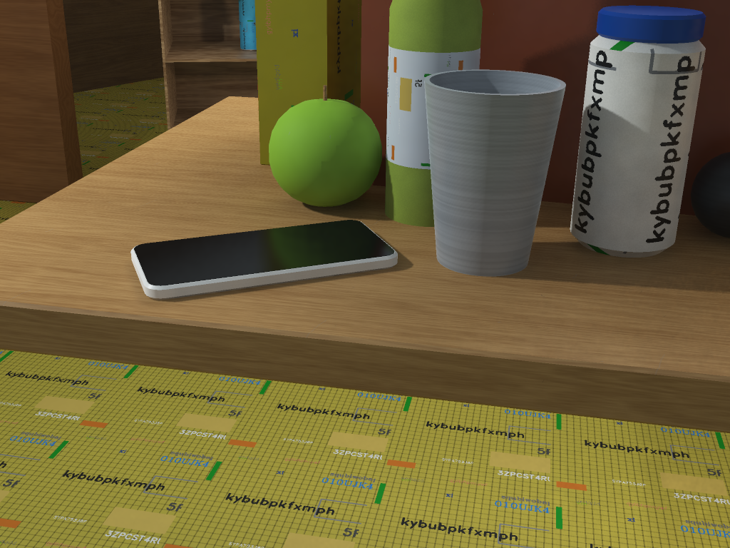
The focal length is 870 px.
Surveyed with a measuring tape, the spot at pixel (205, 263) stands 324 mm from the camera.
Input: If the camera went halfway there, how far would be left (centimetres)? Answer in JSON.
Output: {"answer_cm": 16.2}
